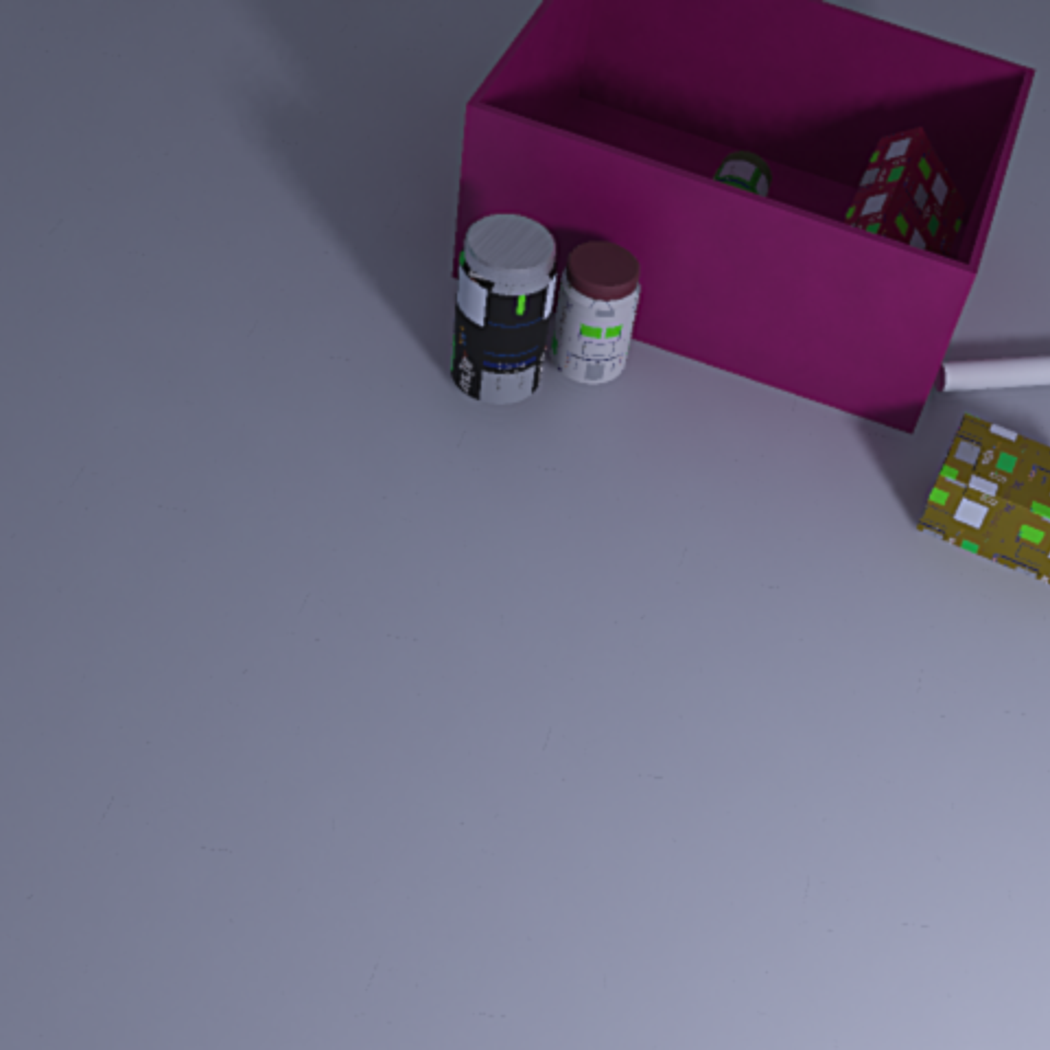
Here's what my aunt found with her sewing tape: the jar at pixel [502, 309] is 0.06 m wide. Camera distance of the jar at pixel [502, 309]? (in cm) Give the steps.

Real span = 6.0 cm (given)
Endpoints: (455, 303), (550, 314)
Span in the image = sqrt((550 - 455)^2 + (314 - 303)^2) = 96 px
Focal length: about 1600 px
Depth = focal length * real span / span in the image = 1600 * 6.0 / 96 = 100.0 cm
